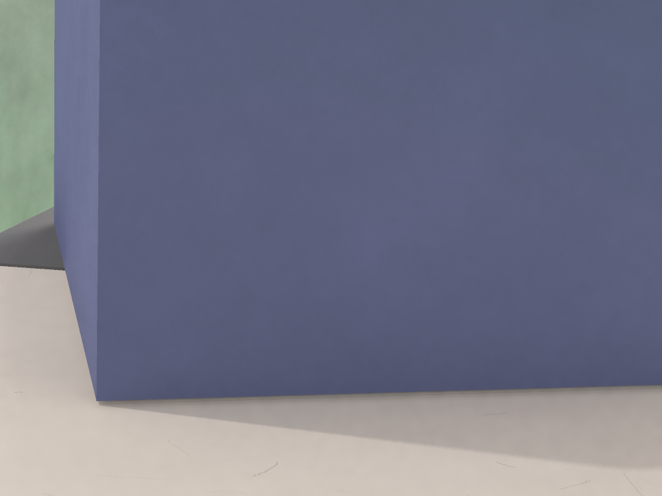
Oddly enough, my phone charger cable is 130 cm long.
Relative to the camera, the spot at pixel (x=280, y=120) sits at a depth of 57.6 cm.
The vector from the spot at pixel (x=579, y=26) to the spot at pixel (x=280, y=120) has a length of 12.7 cm.
